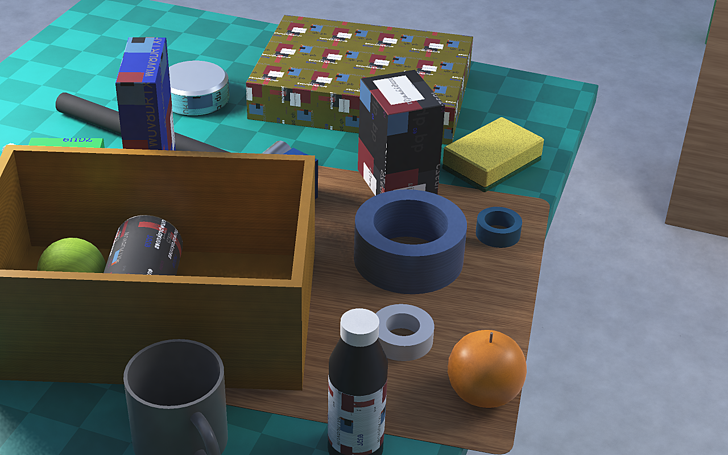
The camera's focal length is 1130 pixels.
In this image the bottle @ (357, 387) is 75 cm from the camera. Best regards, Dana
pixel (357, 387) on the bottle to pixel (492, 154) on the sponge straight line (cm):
40
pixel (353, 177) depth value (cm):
109
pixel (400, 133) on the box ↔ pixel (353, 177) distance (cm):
10
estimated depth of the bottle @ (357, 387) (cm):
75
